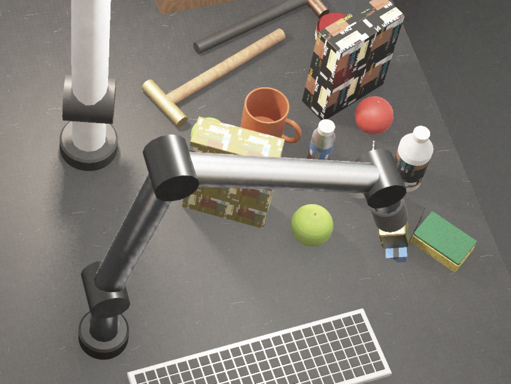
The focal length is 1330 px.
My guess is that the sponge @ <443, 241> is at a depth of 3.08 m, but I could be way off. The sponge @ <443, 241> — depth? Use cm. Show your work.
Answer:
Actual span ≈ 7.2 cm
Opposite edges: (432, 257), (454, 225)
Span in the image = √((454 - 432)² + (257 - 225)²) = 39 px
Distance = focal length × actual span / span in the image = 1330 × 7.2 / 39 = 245.5 cm
